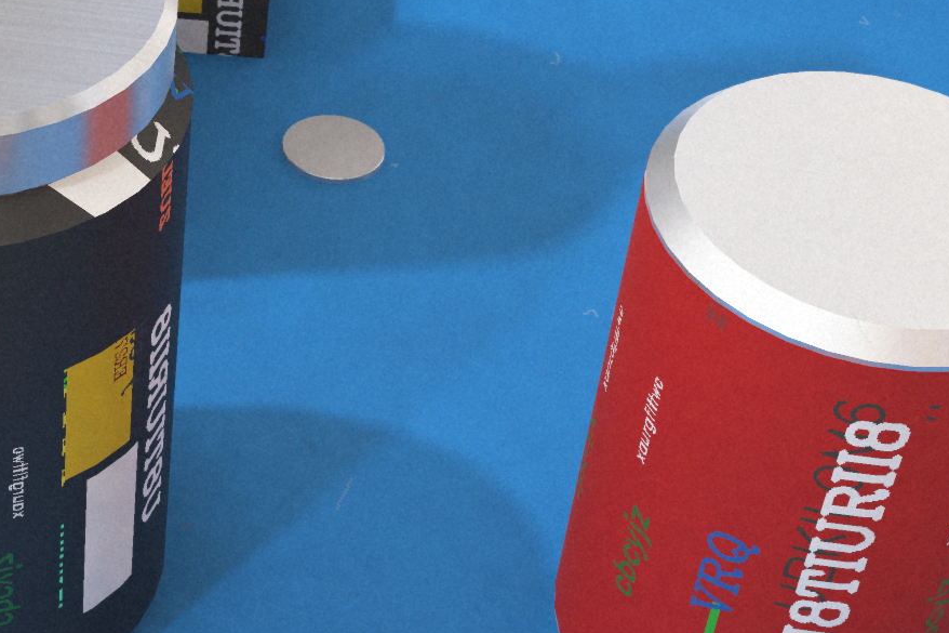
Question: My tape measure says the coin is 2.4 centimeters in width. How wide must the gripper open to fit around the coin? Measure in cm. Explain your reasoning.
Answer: Actual size ≈ 2.4 cm (your figure)
There's nothing to calculate: the width is 2.4 cm.
